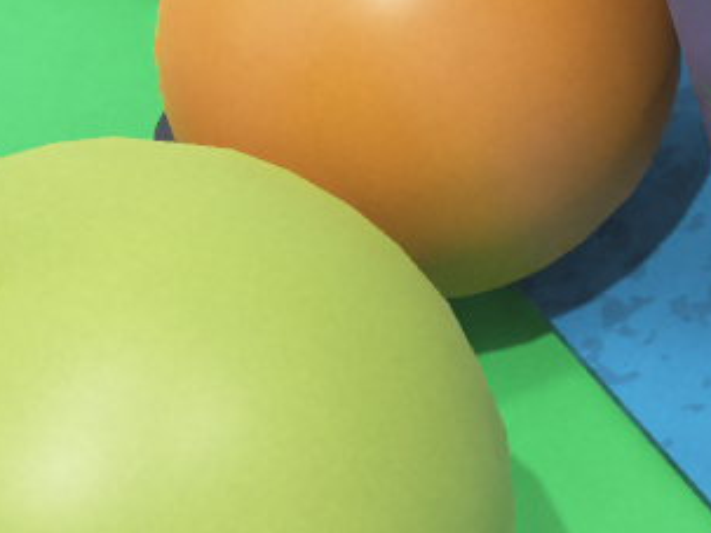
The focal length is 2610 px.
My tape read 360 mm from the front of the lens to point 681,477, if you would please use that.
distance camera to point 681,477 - 360 mm
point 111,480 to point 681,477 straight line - 111 mm
